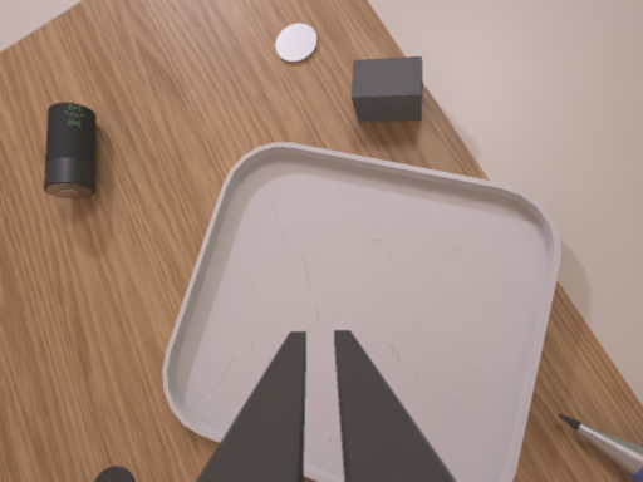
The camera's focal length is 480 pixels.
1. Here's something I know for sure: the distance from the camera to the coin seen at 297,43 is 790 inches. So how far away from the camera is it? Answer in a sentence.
Roughly 10.9 inches. The 790 inches figure must have the wrong number or unit.
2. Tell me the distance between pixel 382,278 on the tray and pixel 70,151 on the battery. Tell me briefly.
It's about 7.4 inches.
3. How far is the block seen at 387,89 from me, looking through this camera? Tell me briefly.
Approximately 9.1 inches.
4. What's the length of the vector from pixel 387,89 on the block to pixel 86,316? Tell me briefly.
That's roughly 8.1 inches.
